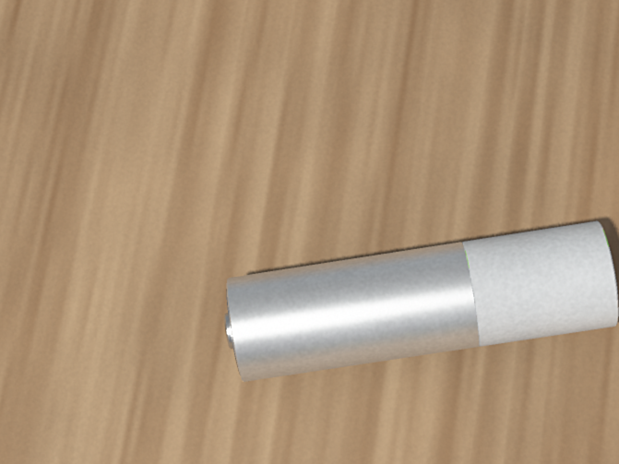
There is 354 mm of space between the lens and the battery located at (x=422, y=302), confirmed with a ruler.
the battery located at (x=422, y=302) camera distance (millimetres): 354
